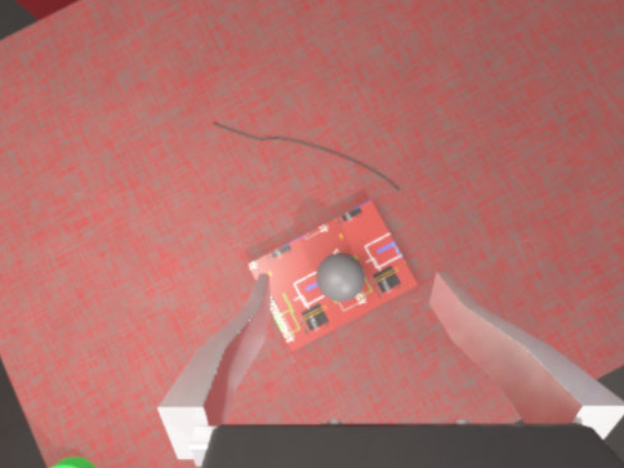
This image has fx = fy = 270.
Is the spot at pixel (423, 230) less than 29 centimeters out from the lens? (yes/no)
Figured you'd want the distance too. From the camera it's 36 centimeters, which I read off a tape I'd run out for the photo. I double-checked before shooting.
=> no
